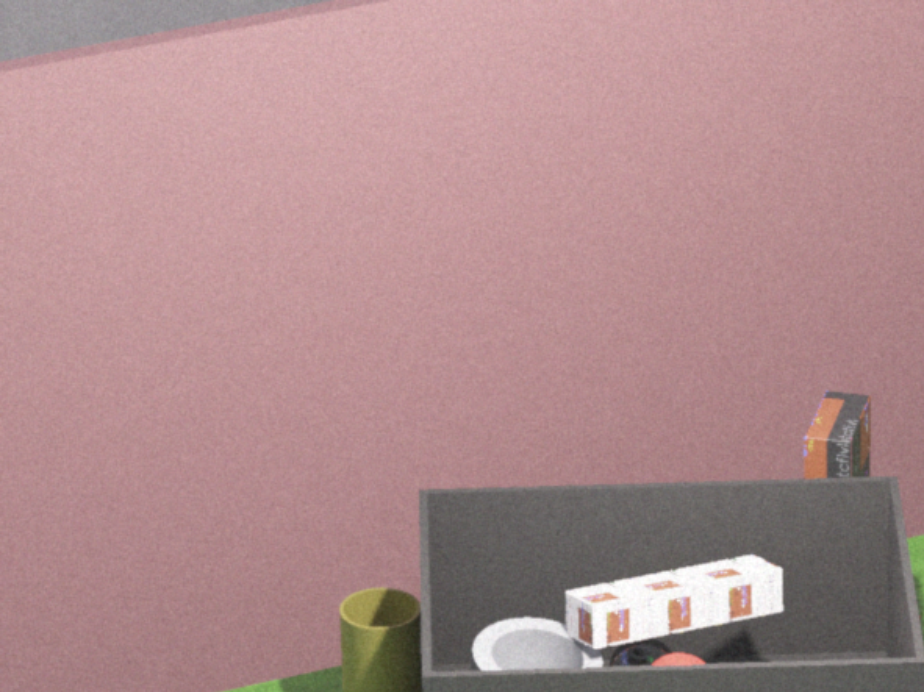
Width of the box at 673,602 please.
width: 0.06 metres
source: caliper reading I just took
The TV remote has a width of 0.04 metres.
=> 0.06 metres
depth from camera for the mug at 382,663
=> 5.89 metres
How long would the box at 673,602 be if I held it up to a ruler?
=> 0.22 metres
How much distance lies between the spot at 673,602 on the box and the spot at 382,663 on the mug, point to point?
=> 0.3 metres
